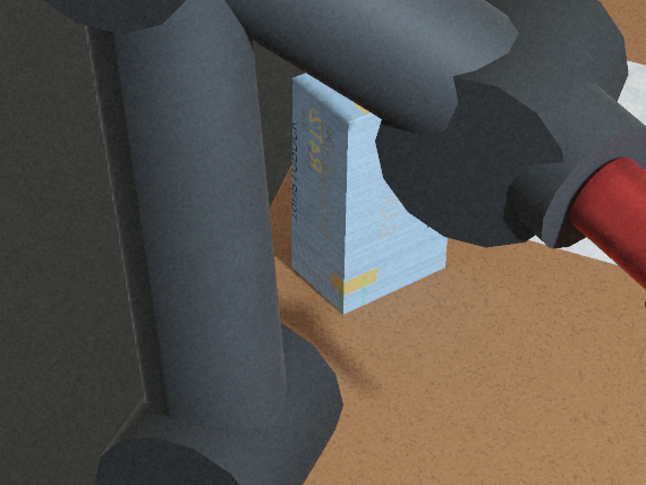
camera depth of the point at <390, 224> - 1344 mm
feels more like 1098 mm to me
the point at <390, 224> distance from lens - 1344 mm
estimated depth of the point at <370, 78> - 919 mm
